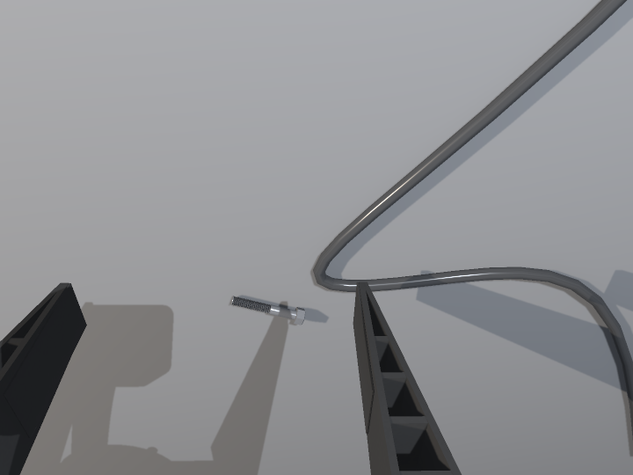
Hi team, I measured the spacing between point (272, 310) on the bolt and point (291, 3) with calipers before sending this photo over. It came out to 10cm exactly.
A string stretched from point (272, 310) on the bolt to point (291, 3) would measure 10cm.
